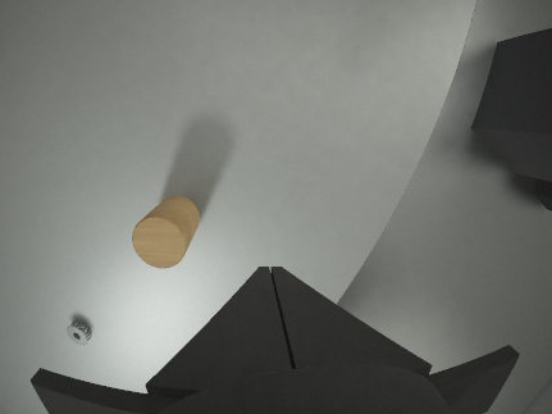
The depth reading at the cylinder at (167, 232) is 0.168 m.
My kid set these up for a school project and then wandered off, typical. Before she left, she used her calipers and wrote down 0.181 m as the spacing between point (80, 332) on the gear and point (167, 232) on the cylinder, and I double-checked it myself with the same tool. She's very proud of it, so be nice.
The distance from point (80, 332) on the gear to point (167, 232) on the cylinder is 0.181 m.
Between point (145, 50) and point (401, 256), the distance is 1.305 m.
